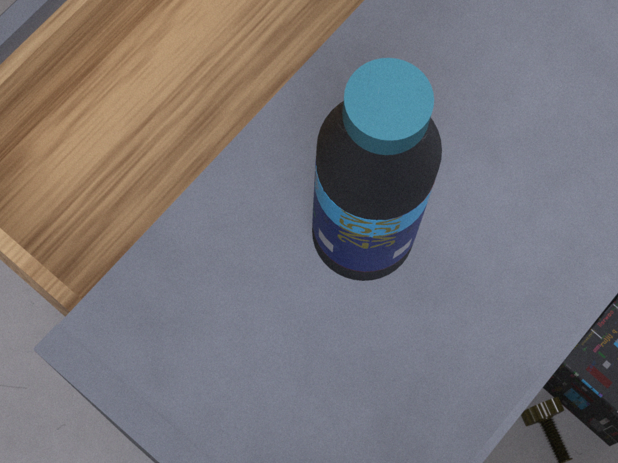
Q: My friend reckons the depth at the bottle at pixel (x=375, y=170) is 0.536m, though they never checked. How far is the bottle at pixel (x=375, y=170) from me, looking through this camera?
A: 0.396m
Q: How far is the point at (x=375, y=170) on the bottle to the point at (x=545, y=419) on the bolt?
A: 0.438m
